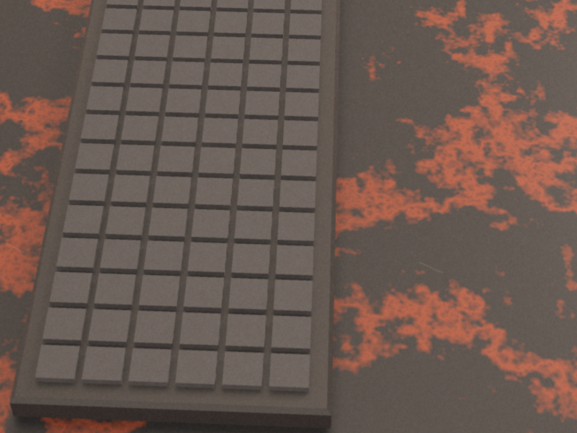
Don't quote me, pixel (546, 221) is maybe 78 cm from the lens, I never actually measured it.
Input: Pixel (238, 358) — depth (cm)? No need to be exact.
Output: 53
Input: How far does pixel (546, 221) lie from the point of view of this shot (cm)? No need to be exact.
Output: 60
